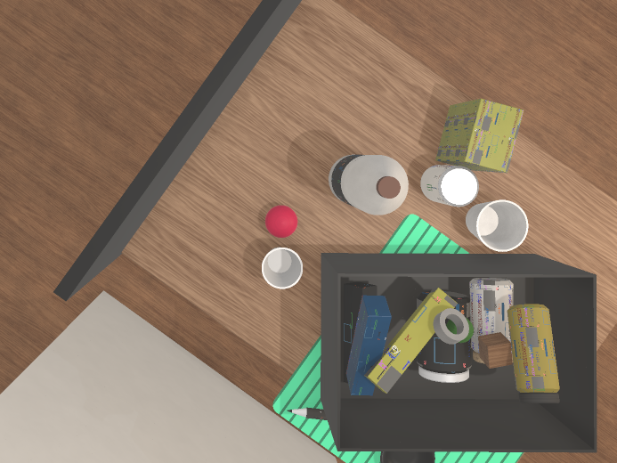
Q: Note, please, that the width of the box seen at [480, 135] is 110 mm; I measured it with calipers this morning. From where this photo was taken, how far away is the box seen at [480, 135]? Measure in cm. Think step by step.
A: Real size = 11.0 cm (given)
Endpoints: (470, 169), (488, 100)
Size in the image = √((488 - 470)² + (169 - 100)²) = 71 px
Focal length ≈ 720 px
Depth = focal length × real size / size in the image = 720 × 11.0 / 71 = 111.5 cm
